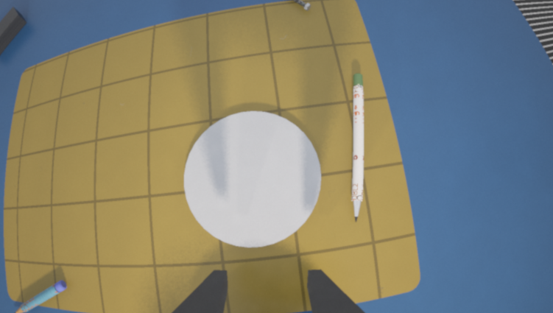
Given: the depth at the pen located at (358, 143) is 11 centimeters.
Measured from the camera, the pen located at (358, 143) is 11 centimeters away.
